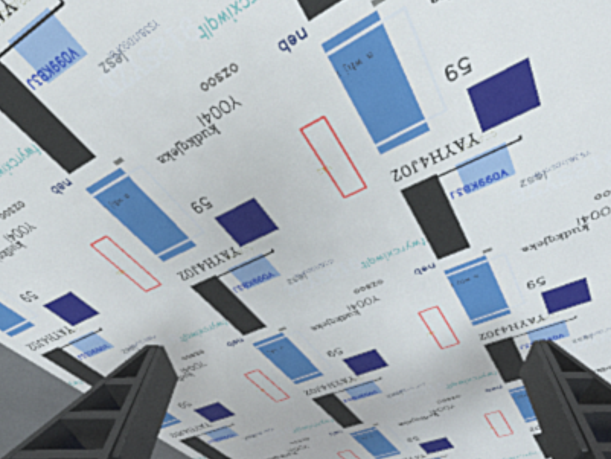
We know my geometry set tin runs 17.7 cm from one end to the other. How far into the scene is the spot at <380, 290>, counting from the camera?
12 cm
